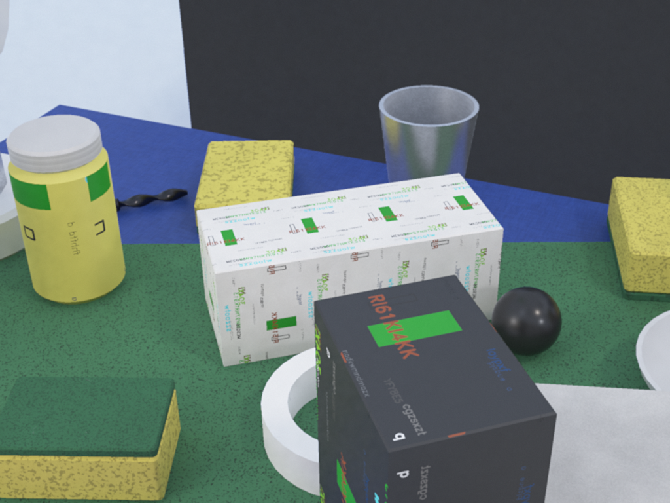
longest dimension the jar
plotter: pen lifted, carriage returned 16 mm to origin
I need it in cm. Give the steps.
Distance from the camera ~ 65.0 cm
Edge pixels: (50, 116), (81, 303)
Apparent size = sqrt((81 - 50)**2 + (303 - 116)**2) = 190 px
Focal length ~ 990 px
Physical size = distance from the camera * apparent size / focal length = 65.0 * 190 / 990 = 12.5 cm
